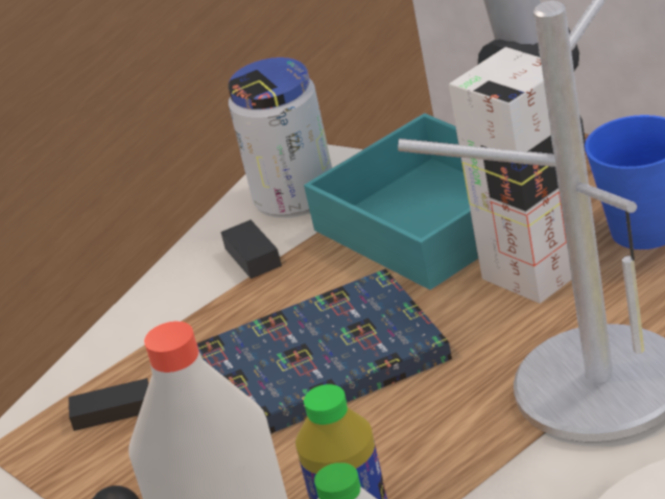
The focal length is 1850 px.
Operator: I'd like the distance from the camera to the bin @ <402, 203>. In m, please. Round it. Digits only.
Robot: 1.8
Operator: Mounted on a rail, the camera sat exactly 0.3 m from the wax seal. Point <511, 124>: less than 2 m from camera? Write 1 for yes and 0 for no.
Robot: 1
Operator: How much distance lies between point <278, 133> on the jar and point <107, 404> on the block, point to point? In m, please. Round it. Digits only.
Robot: 0.3
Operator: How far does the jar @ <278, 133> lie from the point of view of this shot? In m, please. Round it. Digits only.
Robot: 1.7
